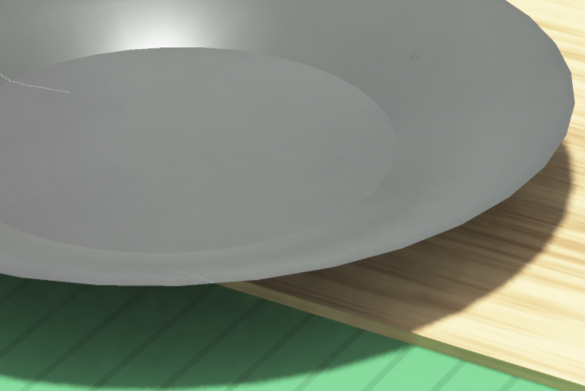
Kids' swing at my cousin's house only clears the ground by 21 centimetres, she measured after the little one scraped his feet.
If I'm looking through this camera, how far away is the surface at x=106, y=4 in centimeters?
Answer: 68.9 centimetres
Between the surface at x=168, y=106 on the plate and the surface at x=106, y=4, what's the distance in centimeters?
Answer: 4.4 centimetres
